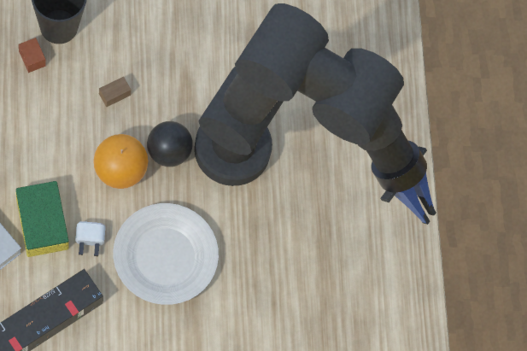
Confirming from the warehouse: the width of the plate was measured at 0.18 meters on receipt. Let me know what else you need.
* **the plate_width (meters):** 0.18
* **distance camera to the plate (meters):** 3.37
